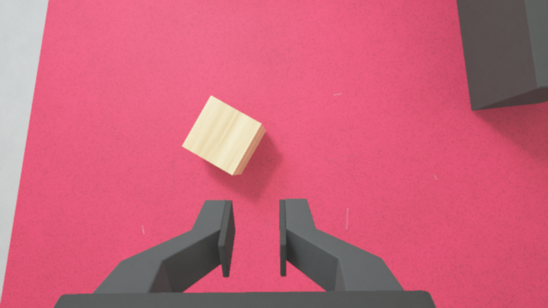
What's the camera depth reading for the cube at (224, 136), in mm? ~233mm
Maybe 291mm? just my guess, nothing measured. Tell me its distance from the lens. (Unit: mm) ~233mm
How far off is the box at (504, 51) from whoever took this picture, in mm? ~216mm
